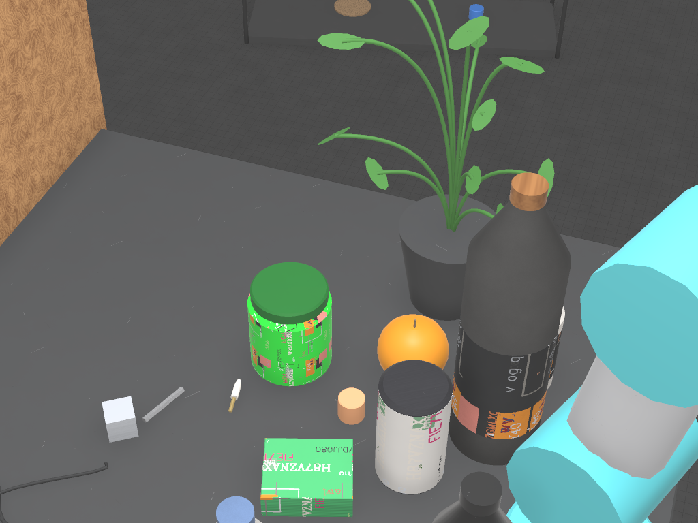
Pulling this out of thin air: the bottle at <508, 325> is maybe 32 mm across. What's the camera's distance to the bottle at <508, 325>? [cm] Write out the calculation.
Actual size ≈ 8.5 cm
Edge pixels: (461, 313), (559, 324)
Size in the image = √((559 - 461)² + (324 - 313)²) = 99 px
Focal length ≈ 1150 px
Depth = focal length · actual size / size in the image = 1150 · 8.5 / 99 = 98.7 cm
